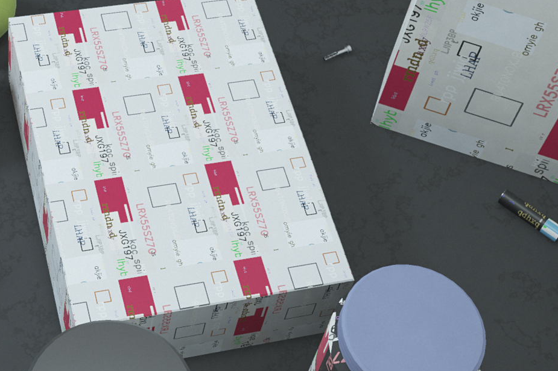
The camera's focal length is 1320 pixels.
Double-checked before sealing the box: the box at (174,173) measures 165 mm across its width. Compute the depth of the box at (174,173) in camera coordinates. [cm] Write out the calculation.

True size ≈ 16.5 cm (from the question)
Endpoints: (35, 202), (306, 145)
Size in the image = sqrt((306 - 35)^2 + (202 - 145)^2) = 277 px
Distance = focal length * true size / size in the image = 1320 * 16.5 / 277 = 78.6 cm
